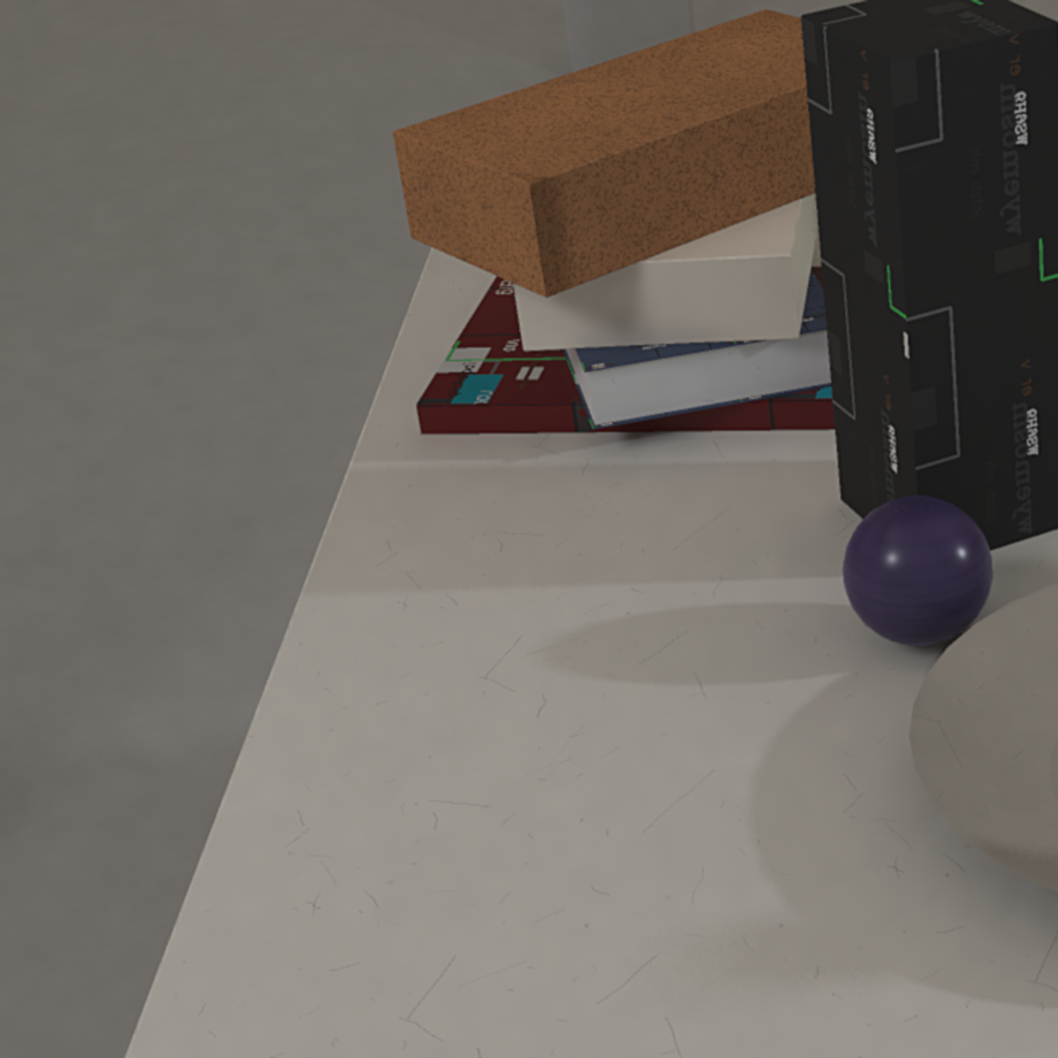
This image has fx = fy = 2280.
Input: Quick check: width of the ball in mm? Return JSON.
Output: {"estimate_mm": 55}
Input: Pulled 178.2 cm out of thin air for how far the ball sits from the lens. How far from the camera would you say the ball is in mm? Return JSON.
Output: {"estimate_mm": 834}
